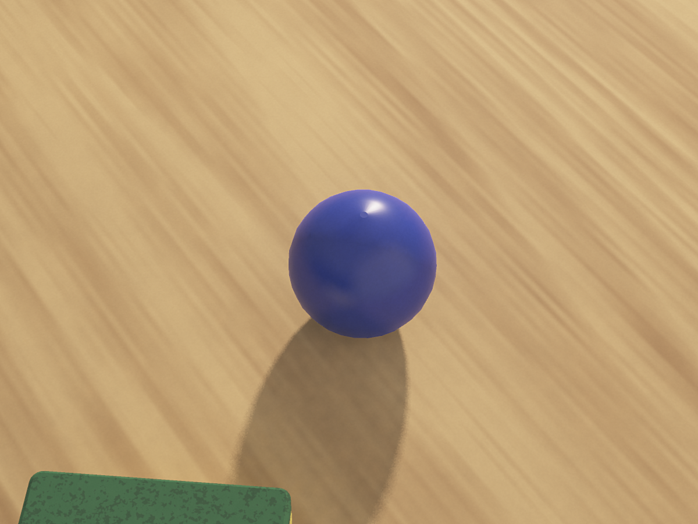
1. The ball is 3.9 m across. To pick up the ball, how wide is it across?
Roughly 3.9 centimeters. The 3.9 m figure must have the wrong number or unit.
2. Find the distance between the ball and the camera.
33.3 centimeters.
